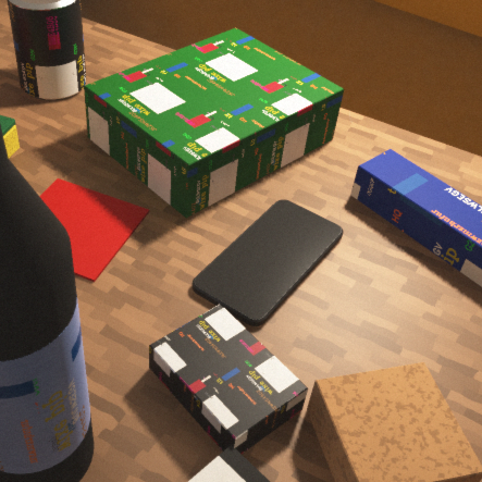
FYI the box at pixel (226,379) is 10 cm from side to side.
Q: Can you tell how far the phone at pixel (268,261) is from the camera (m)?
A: 0.603
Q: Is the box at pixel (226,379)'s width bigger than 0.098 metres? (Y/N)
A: Y.
